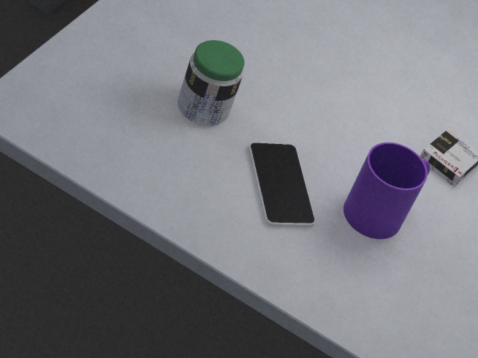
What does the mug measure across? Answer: ~9 centimetres
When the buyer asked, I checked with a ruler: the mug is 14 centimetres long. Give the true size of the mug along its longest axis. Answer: 14 centimetres
